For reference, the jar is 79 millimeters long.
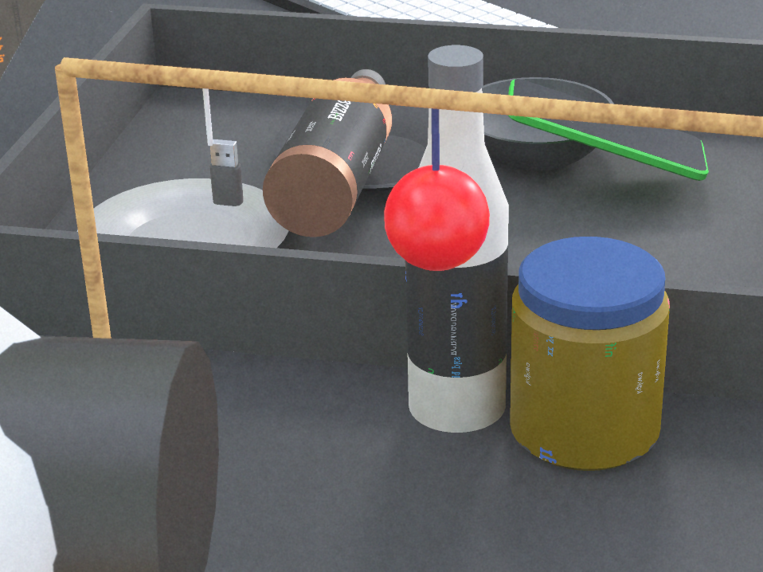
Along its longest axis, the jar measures 79 millimeters.
